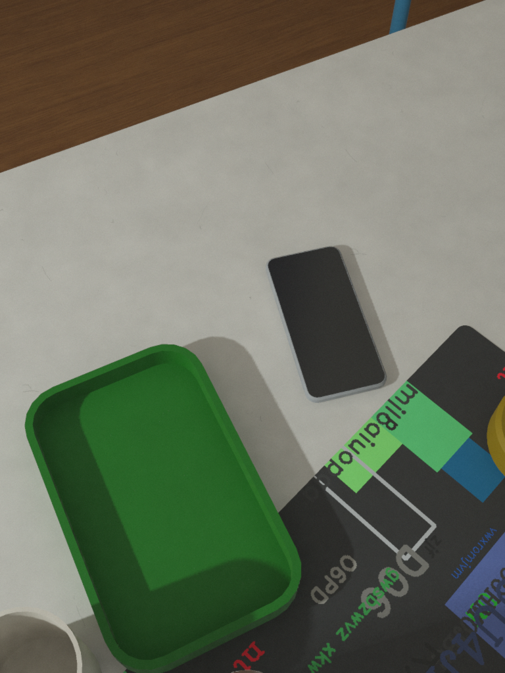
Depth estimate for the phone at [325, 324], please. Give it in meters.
Somewhere near 0.759 metres.

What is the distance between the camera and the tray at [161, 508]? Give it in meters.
That's 0.682 metres.

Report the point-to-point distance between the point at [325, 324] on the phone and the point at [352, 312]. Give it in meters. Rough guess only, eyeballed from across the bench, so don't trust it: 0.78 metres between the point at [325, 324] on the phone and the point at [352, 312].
Somewhere around 0.028 metres.

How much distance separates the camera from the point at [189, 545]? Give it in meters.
Roughly 0.667 metres.

